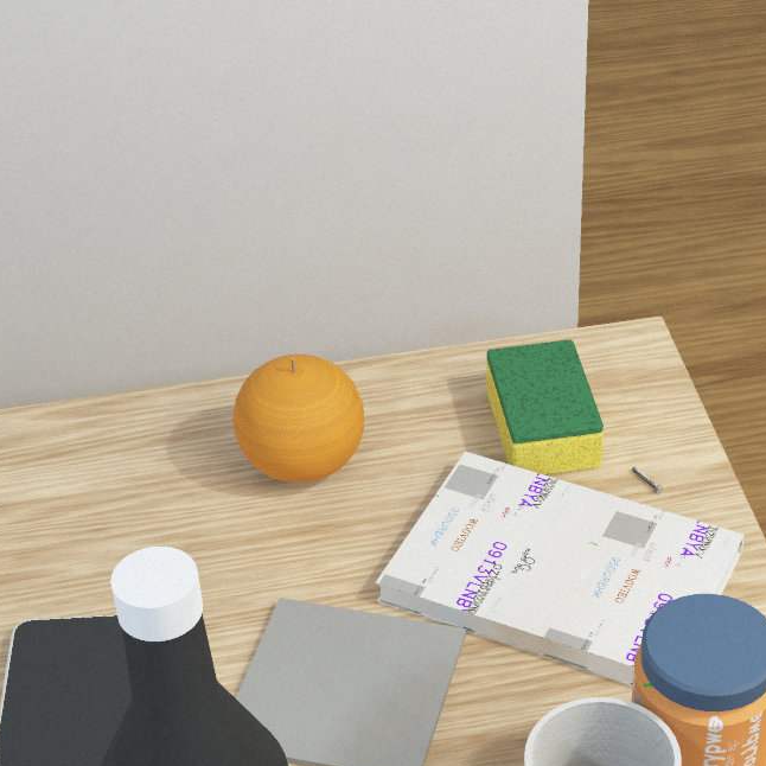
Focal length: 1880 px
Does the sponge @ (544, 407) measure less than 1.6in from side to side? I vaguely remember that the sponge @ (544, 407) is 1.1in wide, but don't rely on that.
no
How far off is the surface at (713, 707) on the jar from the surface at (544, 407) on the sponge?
12.4in
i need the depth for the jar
33.7in
